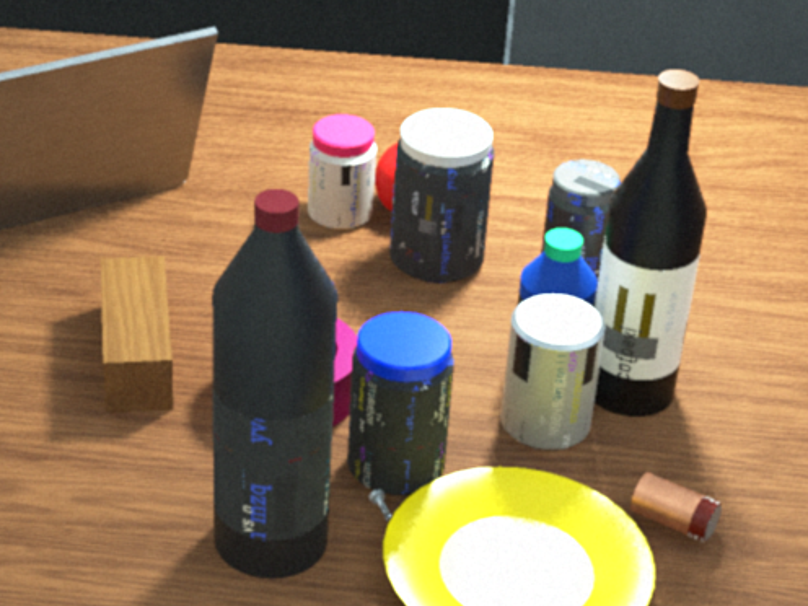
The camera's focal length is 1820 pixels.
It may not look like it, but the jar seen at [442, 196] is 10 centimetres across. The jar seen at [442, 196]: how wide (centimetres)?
10 centimetres
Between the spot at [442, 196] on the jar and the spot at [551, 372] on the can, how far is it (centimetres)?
28 centimetres
